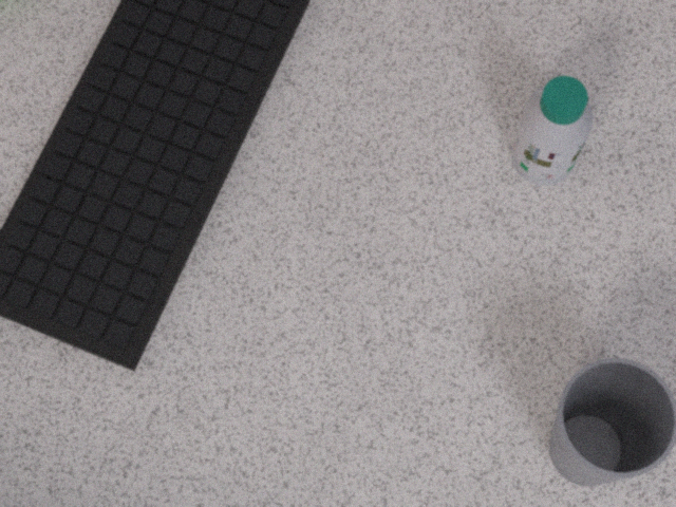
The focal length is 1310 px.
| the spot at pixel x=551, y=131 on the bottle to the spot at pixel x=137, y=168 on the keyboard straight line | 294 mm |
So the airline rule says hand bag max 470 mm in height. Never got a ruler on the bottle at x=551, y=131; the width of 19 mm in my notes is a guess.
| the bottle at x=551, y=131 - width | 45 mm |
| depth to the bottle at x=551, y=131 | 876 mm |
